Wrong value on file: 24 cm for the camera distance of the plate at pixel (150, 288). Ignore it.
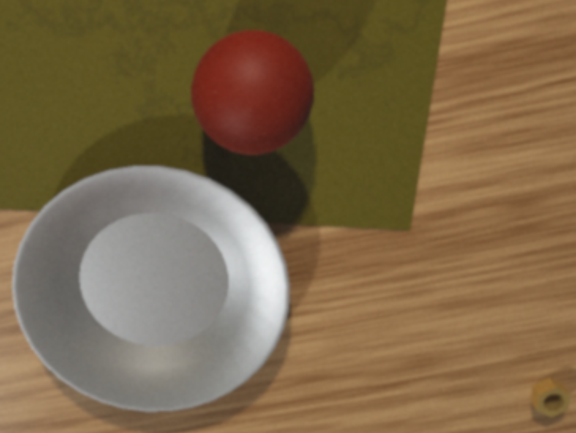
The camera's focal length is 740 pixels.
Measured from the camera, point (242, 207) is 39 cm away.
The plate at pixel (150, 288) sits 42.3 cm from the camera.
